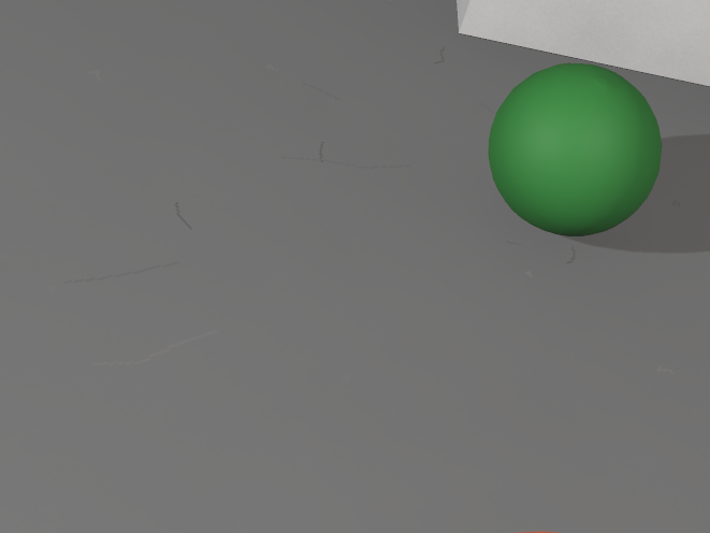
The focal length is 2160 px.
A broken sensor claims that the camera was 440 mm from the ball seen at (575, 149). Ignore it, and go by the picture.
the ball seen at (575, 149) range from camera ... 511 mm.
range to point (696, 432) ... 497 mm.
